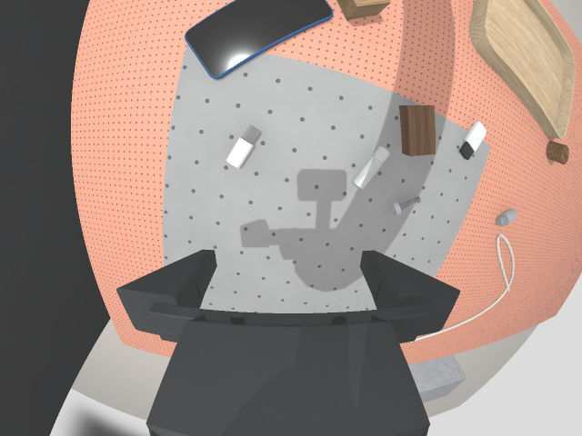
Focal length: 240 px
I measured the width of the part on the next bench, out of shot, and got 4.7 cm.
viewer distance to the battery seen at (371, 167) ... 23.6 cm
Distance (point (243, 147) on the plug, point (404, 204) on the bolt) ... 19 cm
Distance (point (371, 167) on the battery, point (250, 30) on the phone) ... 18.6 cm
